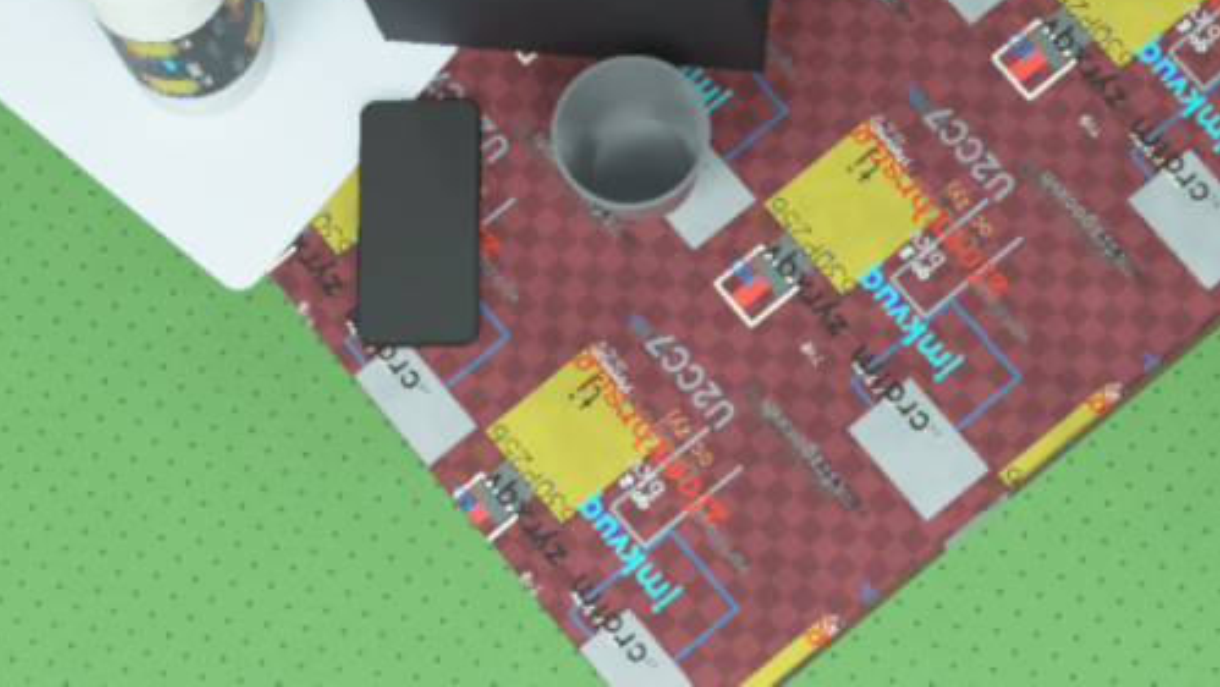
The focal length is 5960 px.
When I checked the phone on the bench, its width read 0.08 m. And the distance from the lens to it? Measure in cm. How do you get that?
Physical size ≈ 8.0 cm (your figure)
Endpoints: (358, 223), (480, 223)
Size in pixels = 480 − 358 = 122 px
Distance from the camera = focal length × physical size ÷ size in pixels = 5960 × 8.0 ÷ 122 = 390.8 cm
